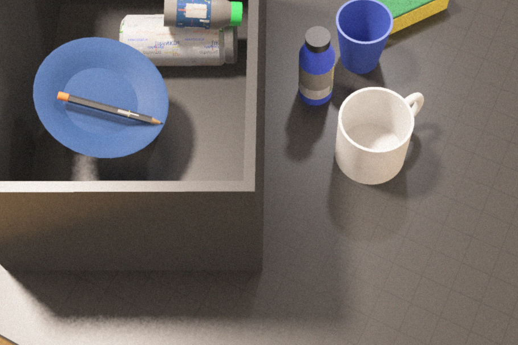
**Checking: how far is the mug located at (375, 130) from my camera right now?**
38.4 inches

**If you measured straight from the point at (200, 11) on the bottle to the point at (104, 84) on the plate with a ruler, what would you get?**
5.7 inches

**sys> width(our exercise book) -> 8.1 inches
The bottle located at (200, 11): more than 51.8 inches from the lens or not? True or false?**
false

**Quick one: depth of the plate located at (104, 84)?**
36.1 inches

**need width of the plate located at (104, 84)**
6.1 inches

